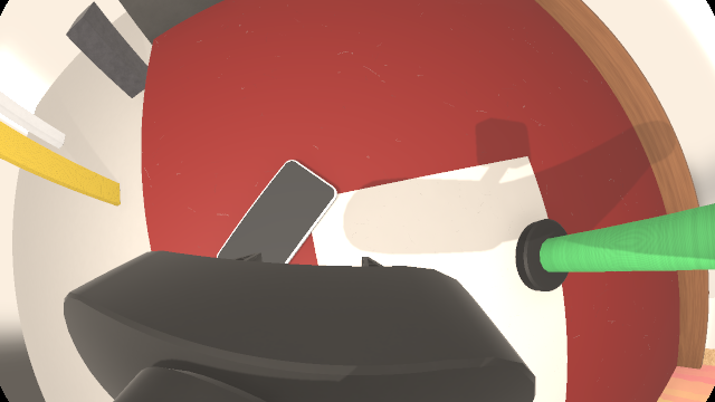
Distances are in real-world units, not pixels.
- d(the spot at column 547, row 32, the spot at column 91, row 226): 247.9 centimeters
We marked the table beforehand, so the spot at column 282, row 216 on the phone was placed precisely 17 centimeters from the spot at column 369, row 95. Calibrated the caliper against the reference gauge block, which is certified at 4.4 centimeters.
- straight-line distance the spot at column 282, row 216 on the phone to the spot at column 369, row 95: 17 centimeters
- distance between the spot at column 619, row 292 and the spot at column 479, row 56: 43.3 centimeters
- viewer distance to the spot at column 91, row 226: 94.5 centimeters
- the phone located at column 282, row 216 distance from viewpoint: 23.4 centimeters
